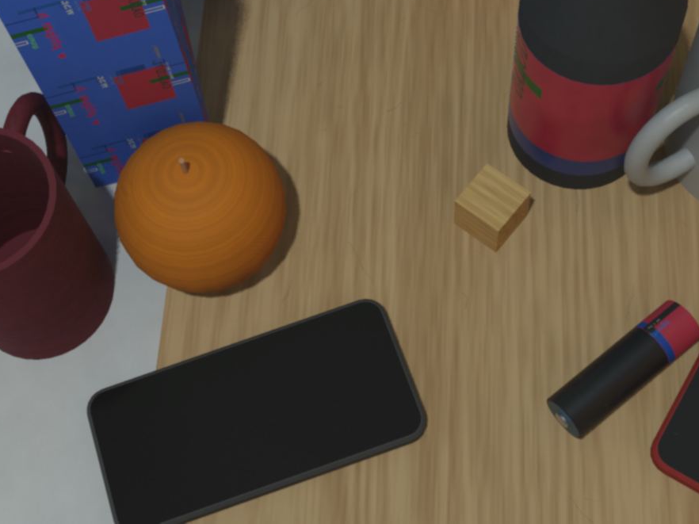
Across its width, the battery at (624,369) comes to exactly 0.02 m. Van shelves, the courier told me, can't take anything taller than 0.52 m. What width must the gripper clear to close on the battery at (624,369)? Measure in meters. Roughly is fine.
0.02 m.
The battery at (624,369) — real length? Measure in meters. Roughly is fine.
0.07 m.
